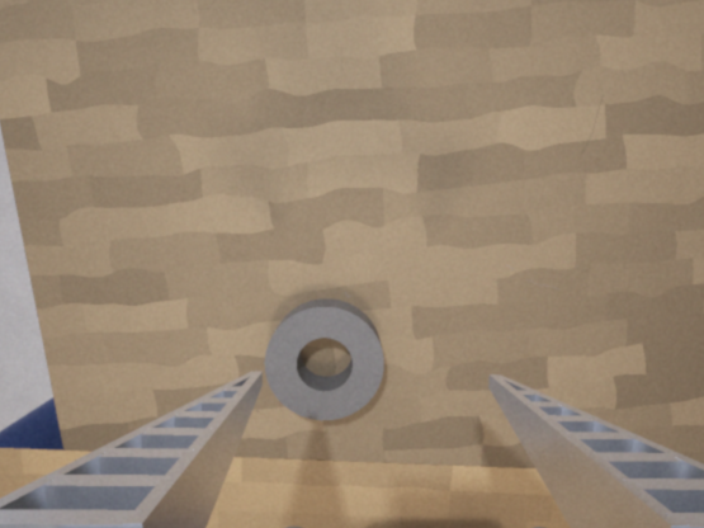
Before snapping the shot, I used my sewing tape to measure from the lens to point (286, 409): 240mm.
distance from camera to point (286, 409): 240mm
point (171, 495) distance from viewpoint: 67mm
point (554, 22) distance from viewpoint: 206mm
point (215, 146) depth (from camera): 216mm
